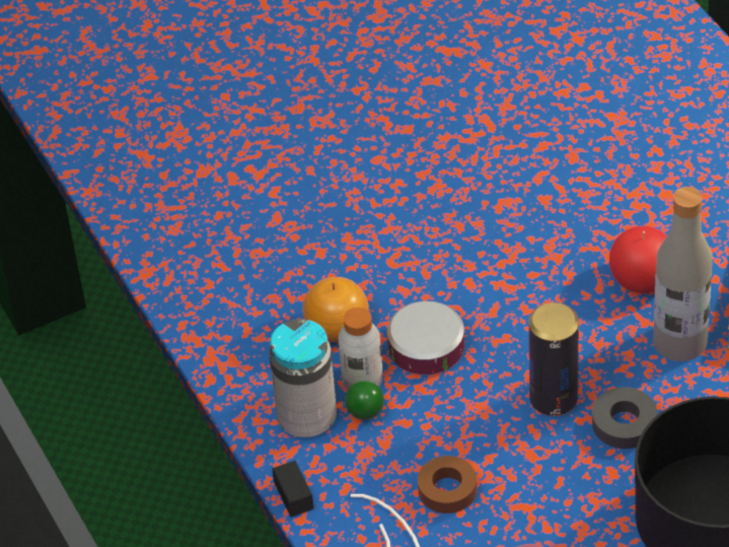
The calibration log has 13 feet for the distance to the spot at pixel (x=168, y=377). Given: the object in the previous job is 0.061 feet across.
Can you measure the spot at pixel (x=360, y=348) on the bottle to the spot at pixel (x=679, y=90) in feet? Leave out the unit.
2
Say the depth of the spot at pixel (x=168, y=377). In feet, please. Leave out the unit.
13
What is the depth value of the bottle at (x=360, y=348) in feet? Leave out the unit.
10
